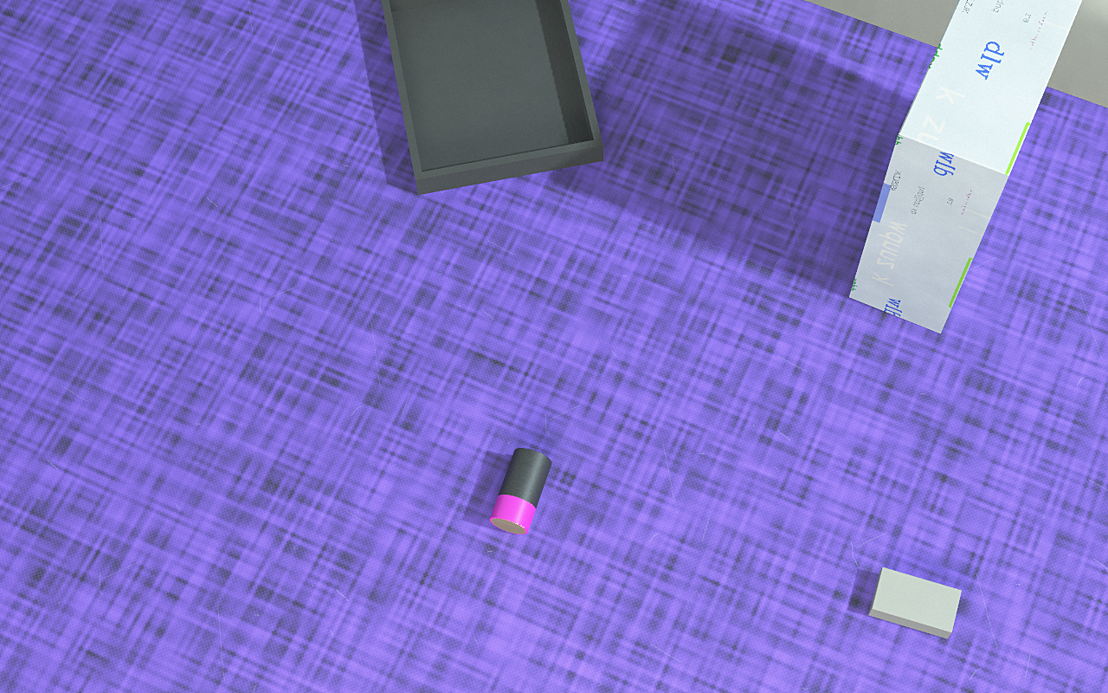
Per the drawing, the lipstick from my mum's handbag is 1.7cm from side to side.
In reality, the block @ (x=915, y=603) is 3.1cm wide.
